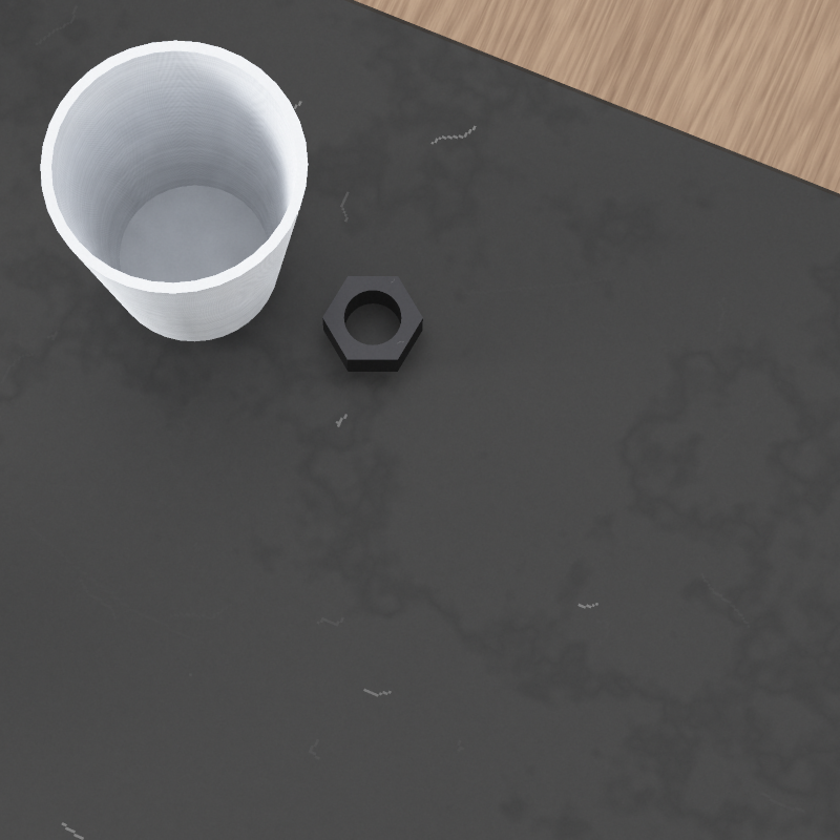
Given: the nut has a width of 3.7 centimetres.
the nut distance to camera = 103.7 centimetres
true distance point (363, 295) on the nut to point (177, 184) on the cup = 8.5 centimetres
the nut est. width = 3.7 centimetres
